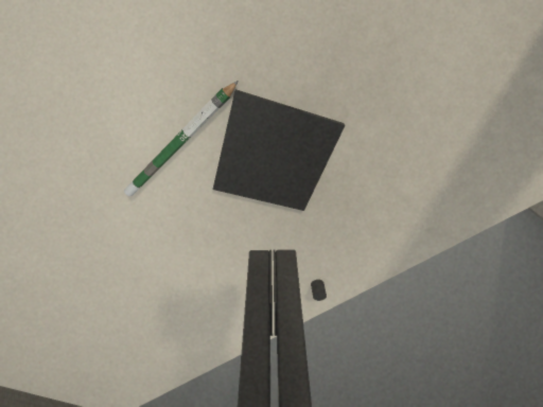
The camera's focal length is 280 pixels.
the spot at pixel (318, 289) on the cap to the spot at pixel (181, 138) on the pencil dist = 8.2 inches
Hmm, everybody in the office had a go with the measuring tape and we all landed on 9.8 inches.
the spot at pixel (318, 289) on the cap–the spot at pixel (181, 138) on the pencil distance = 9.8 inches
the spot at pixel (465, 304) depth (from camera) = 78.7 inches
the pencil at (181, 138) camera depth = 9.5 inches
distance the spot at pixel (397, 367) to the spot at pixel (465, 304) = 39 inches
